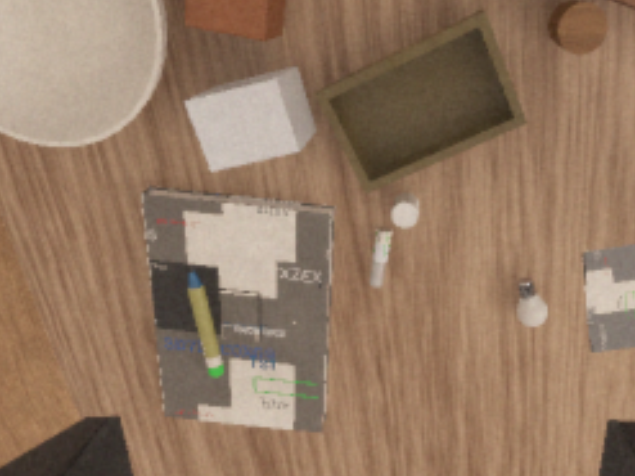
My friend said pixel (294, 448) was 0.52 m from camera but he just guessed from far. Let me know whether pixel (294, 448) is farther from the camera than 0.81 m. no
